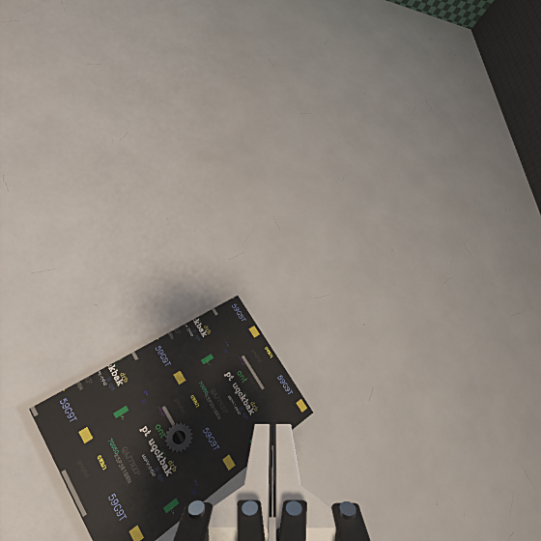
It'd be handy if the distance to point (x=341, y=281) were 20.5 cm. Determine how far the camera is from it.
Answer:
roughly 52.4 cm
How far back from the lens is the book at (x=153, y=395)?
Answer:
roughly 38.6 cm
